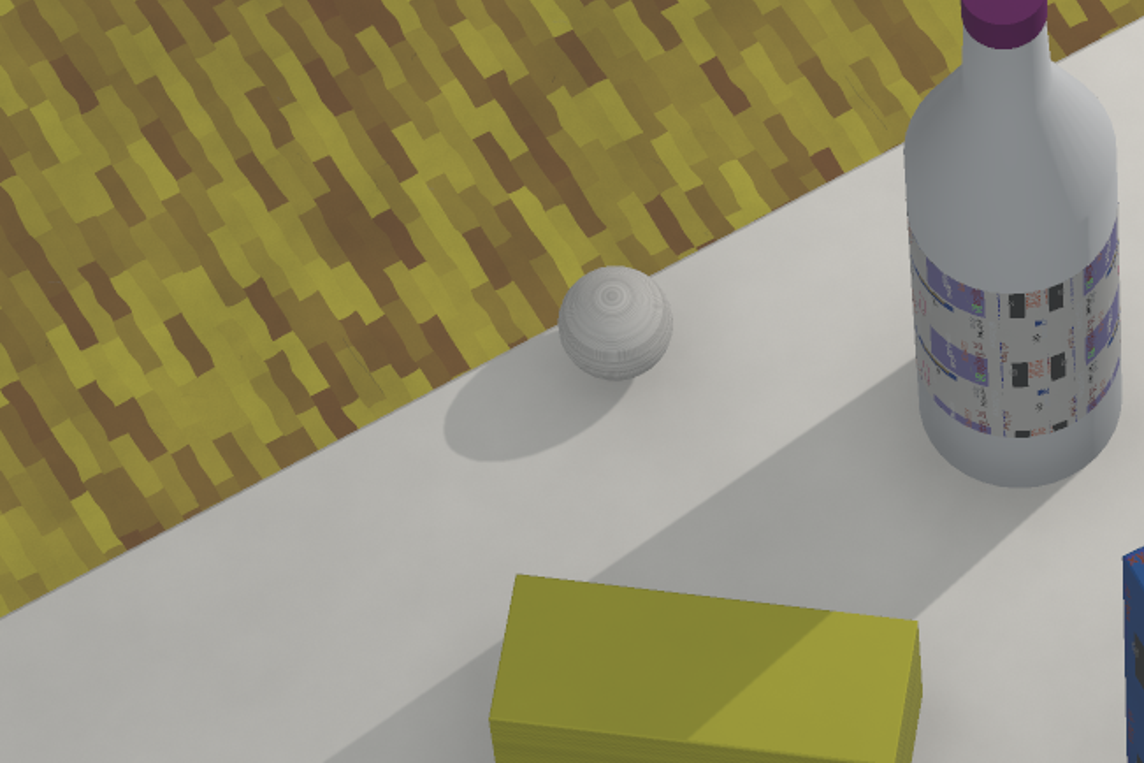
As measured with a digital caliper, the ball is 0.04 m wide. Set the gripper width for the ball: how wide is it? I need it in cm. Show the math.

Physical span ≈ 4.0 cm (your figure)
There's nothing to calculate: the width is 4.0 cm.
